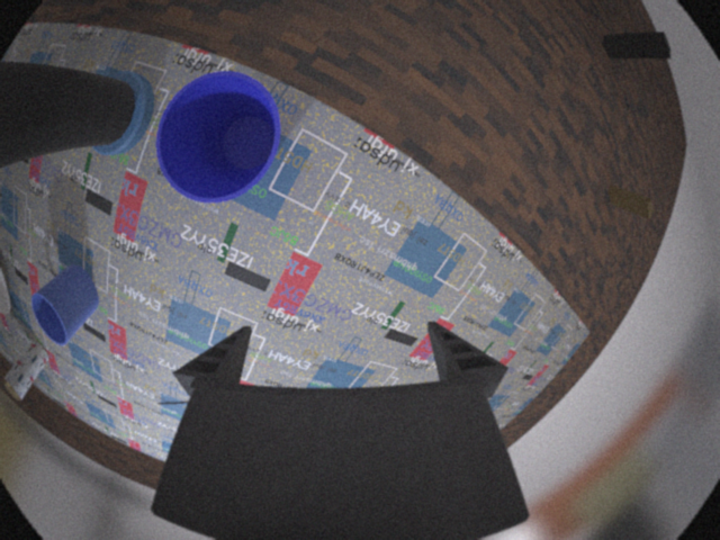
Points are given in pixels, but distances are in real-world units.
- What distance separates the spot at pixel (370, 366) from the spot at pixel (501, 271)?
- Around 0.233m.
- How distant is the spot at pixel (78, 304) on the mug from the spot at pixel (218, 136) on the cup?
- Around 0.273m.
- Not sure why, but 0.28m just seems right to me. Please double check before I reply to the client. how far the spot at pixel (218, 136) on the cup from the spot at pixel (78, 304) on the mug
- Around 0.273m.
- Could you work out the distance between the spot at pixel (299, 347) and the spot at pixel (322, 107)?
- Around 0.276m.
